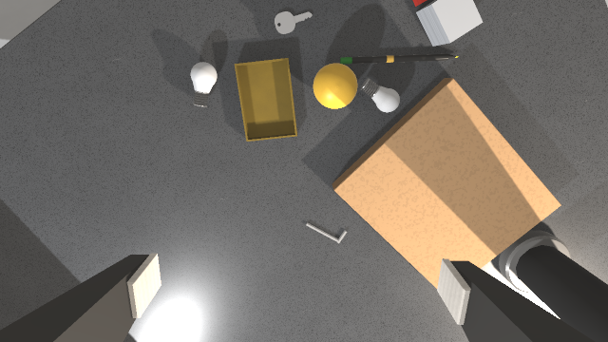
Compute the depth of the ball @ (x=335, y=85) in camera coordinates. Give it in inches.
I'd estimate 14.5 inches.

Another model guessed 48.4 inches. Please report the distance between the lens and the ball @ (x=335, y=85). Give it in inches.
That's 14.5 inches.

